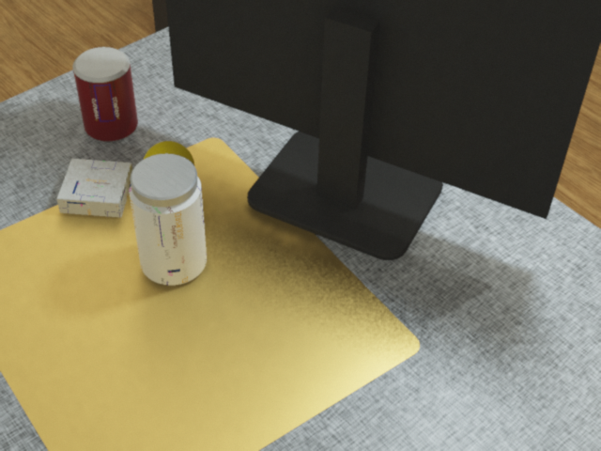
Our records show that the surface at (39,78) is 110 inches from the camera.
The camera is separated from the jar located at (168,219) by 44.1 inches.
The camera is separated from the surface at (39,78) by 110 inches.
